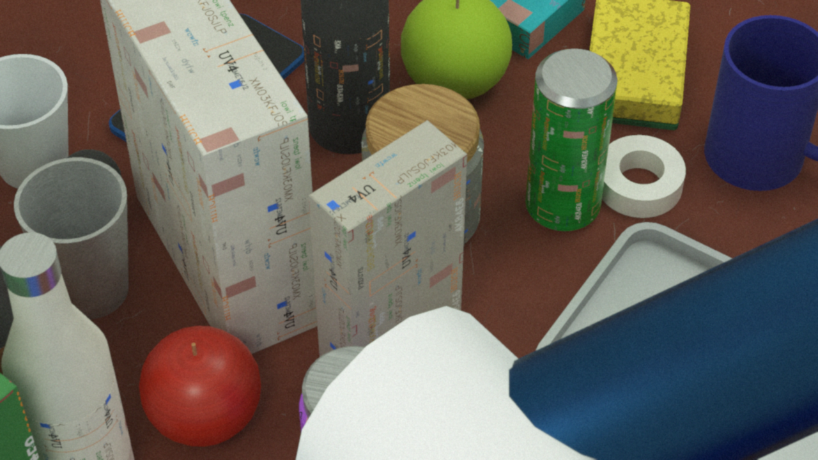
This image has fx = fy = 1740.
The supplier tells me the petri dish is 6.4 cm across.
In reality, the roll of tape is 5.5 cm wide.
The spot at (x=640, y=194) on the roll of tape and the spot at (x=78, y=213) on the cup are 38.5 cm apart.
